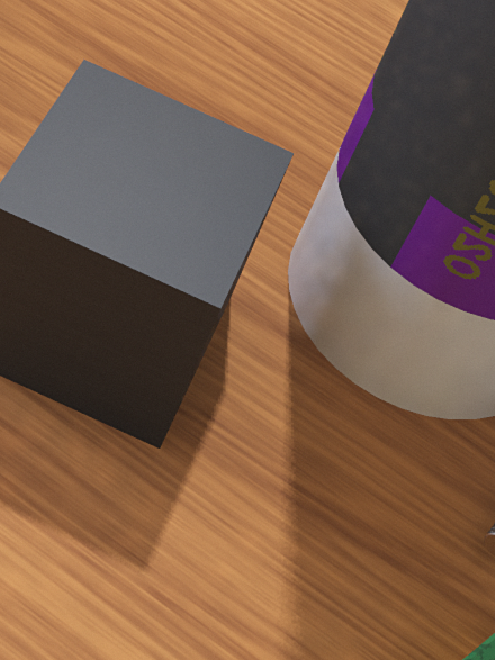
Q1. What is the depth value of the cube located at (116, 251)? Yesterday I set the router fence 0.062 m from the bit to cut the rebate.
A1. about 0.304 m

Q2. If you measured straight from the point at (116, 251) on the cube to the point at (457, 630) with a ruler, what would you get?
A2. about 0.117 m

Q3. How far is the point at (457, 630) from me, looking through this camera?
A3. about 0.335 m

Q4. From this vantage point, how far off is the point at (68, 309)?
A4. about 0.318 m

